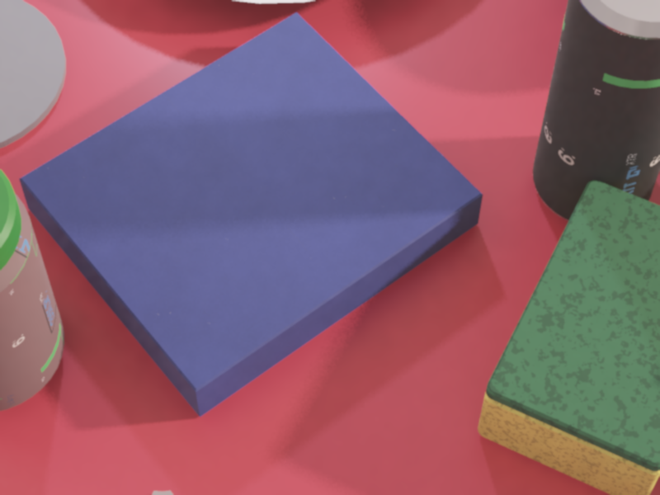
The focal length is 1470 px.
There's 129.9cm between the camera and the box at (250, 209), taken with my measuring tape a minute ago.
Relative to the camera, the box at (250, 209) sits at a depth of 129.9cm.
